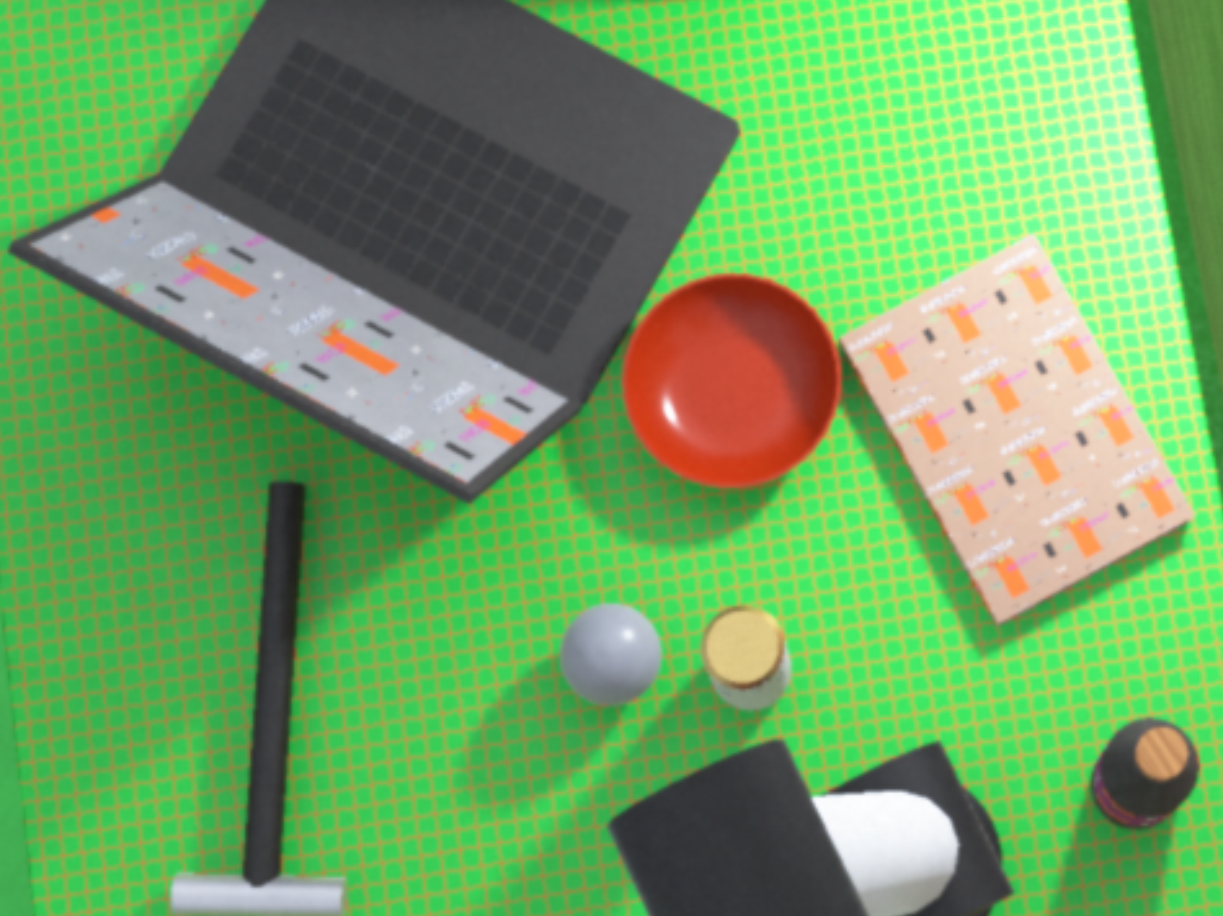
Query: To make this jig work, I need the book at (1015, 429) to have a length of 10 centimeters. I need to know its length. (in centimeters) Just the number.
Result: 22
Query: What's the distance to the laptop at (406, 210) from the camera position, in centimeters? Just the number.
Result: 230
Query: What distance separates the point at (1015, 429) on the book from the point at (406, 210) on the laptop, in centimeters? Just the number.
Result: 44
